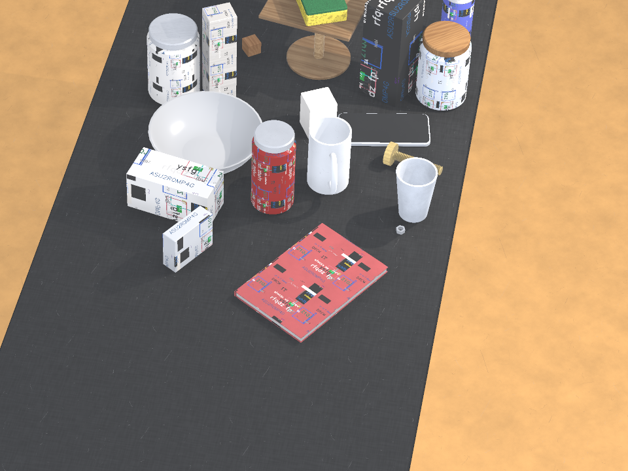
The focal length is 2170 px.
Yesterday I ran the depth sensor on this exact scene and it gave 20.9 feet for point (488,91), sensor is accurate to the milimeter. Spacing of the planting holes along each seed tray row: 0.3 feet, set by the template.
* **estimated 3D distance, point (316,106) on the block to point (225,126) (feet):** 0.7
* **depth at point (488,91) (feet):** 20.9
